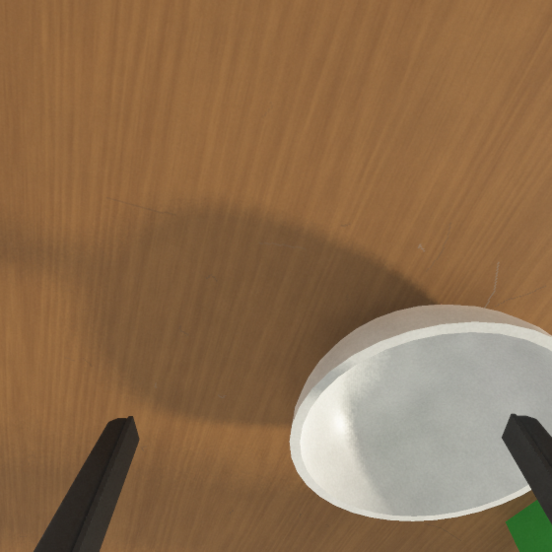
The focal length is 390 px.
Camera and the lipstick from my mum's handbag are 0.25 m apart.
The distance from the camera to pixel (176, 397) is 0.144 m.
